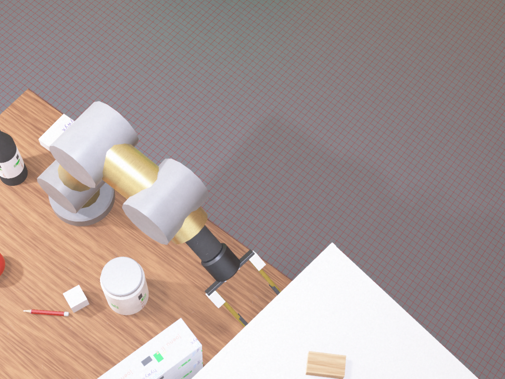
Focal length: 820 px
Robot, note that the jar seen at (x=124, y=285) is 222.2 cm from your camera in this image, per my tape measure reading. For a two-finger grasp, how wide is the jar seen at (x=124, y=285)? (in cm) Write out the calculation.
Depth = 222.2 cm (given)
Opposite edges: (104, 292), (145, 278)
Apparent size = sqrt((145 - 104)**2 + (292 - 278)**2) = 43 px
Actual size = depth * apparent size / focal length = 222.2 * 43 / 820 = 11.7 cm
